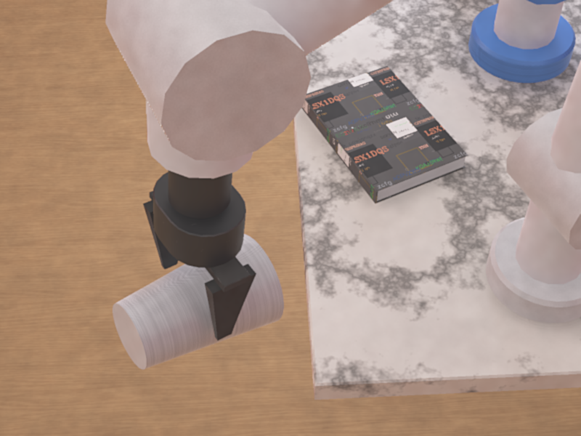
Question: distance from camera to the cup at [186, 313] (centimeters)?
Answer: about 64 centimeters

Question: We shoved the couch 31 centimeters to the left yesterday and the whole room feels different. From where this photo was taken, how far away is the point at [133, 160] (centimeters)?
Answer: about 200.8 centimeters

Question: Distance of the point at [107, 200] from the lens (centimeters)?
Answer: about 193 centimeters

